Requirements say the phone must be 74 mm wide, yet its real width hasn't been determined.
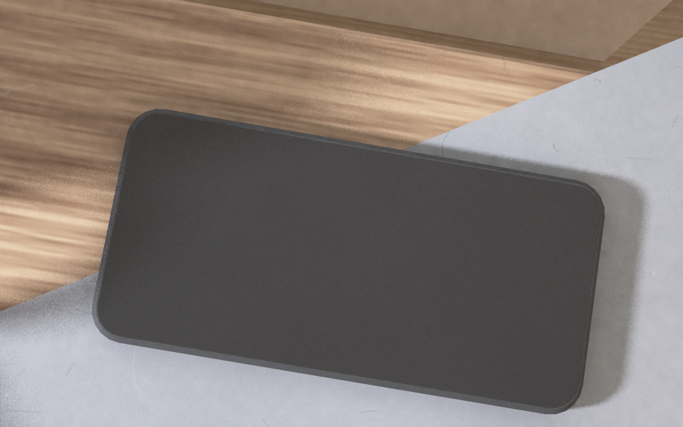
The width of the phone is 71 mm.
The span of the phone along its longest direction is 148 mm.
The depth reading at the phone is 271 mm.
